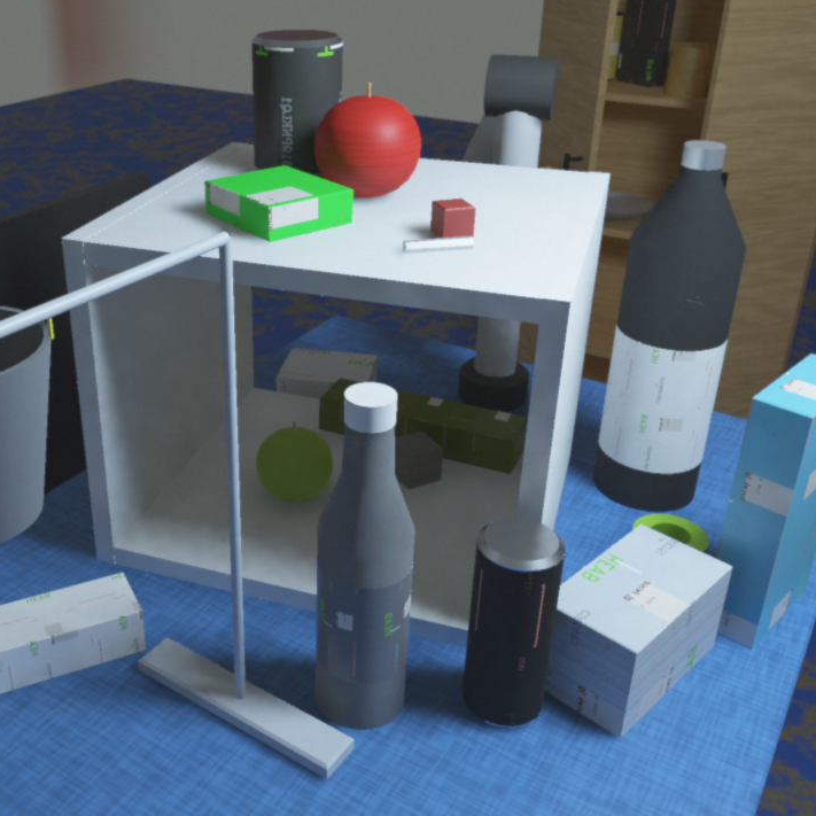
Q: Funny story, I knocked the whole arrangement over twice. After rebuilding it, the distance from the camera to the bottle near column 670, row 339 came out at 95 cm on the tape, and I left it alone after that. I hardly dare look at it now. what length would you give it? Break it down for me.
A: Depth = 95.0 cm (given)
Endpoints: (635, 509), (708, 141)
Size in pixels = sqrt((708 - 635)^2 + (509 - 141)^2) = 375 px
Focal length: about 990 px
Real size = depth * size in pixels / focal length = 95.0 * 375 / 990 = 36.0 cm
